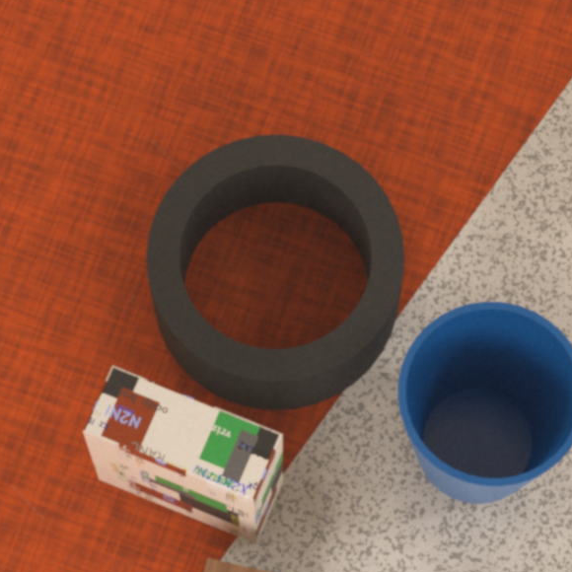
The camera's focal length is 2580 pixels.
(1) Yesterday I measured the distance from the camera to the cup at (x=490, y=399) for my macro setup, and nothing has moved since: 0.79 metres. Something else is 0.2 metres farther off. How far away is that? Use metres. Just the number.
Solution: 0.99
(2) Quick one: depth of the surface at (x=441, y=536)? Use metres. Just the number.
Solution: 0.78
